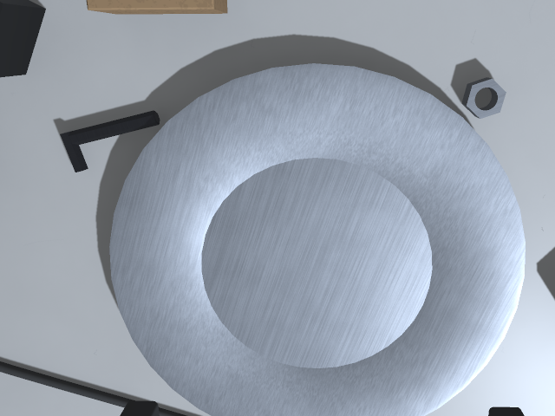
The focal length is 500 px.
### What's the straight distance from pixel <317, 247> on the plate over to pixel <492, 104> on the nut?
0.131 m

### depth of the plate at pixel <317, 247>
0.308 m

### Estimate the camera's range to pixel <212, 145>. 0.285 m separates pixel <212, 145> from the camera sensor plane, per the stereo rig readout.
0.285 m

